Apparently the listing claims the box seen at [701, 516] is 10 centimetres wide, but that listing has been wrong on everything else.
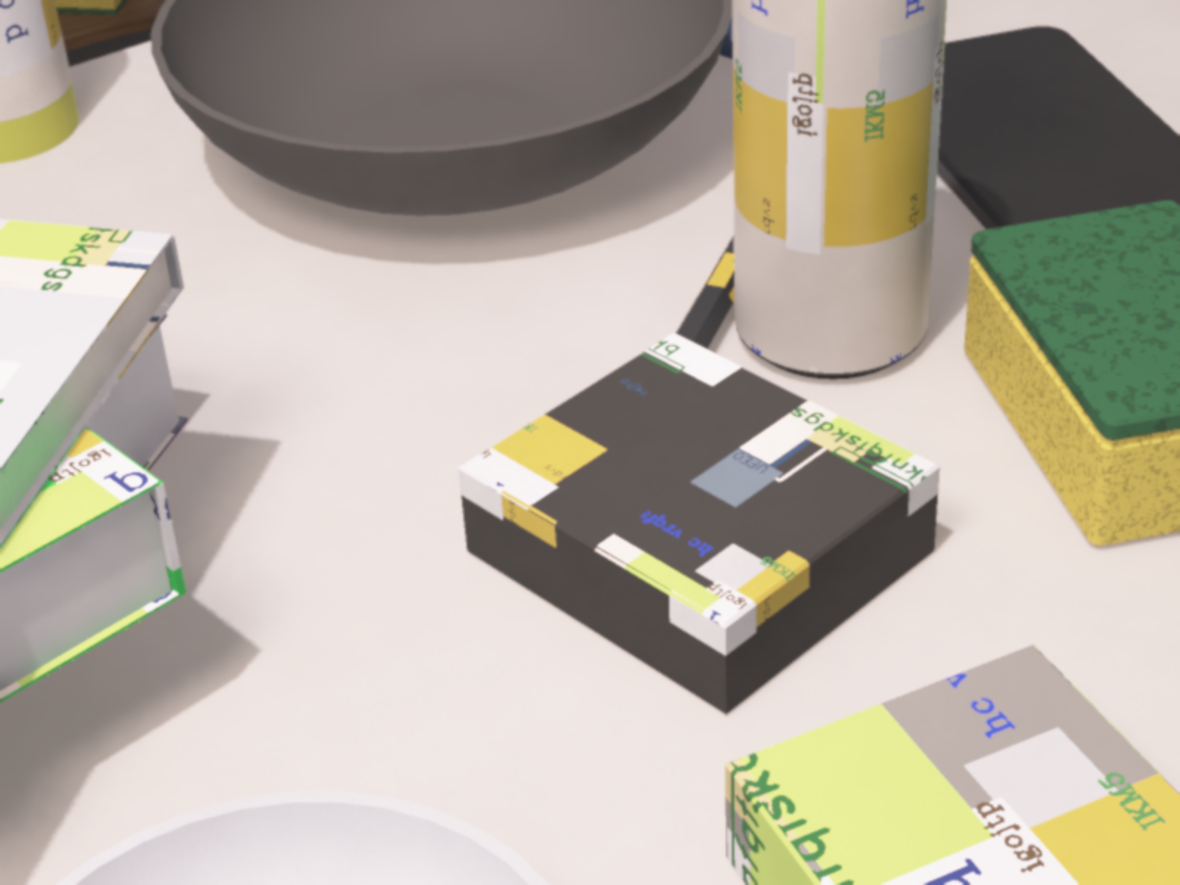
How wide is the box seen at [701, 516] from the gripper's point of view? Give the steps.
Depth ≈ 50.7 cm
Endpoints: (549, 411), (861, 608)
Size in pixels = √((861 − 549)² + (608 − 411)²) = 369 px
Focal length ≈ 2130 px
Physical size = depth × size in pixels / focal length = 50.7 × 369 / 2130 = 8.8 cm
